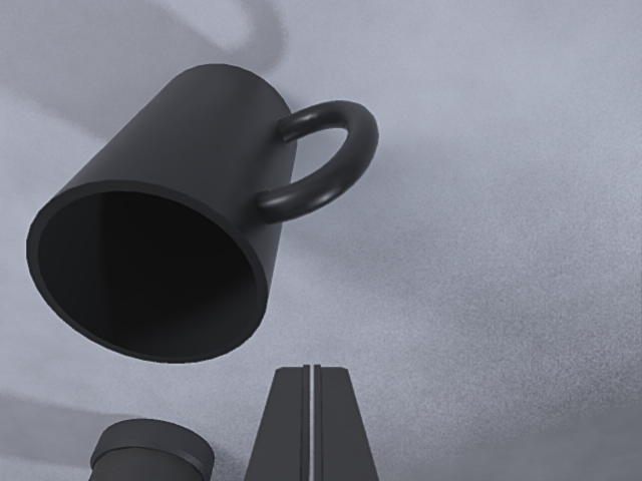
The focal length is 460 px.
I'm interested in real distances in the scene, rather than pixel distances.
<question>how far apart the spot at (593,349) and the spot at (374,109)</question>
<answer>20.4 cm.</answer>
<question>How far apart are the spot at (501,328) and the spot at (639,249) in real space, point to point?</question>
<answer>8.2 cm.</answer>
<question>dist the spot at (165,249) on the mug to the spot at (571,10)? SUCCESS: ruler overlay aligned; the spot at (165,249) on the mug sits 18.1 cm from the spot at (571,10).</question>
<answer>18.1 cm.</answer>
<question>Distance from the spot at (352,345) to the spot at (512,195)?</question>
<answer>13 cm.</answer>
